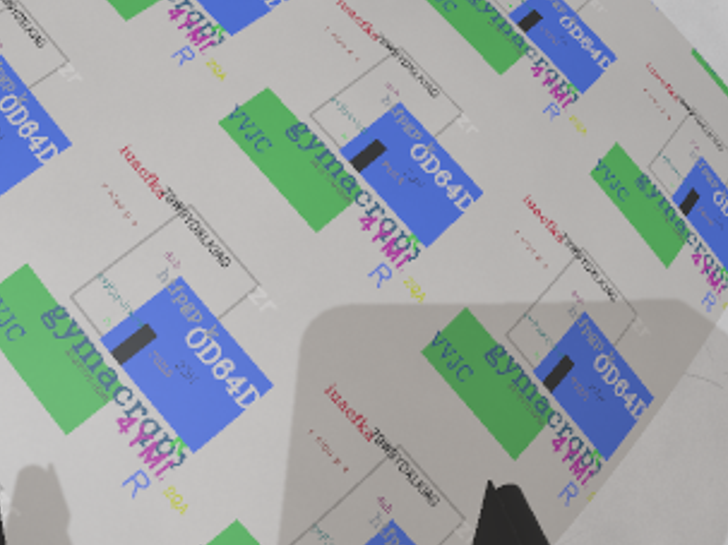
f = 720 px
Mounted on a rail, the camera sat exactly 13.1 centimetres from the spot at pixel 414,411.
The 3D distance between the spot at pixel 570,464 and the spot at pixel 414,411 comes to 3.6 centimetres.
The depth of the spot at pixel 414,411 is 13.1 centimetres.
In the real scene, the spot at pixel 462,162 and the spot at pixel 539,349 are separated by 4.1 centimetres, point to point.
